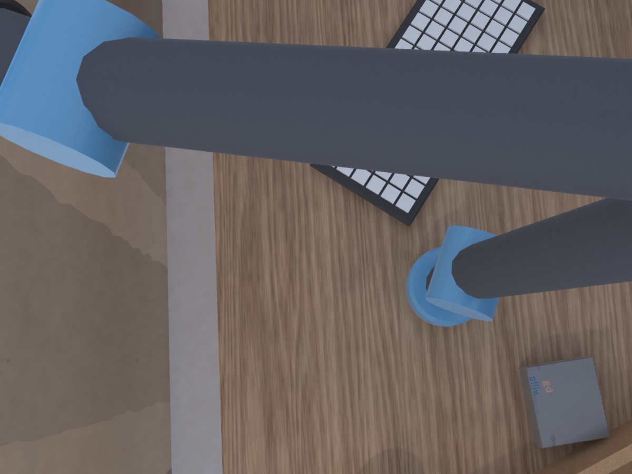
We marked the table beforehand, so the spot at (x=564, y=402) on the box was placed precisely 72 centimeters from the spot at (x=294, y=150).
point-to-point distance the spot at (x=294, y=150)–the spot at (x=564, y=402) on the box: 72 centimeters
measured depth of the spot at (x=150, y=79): 40 centimeters
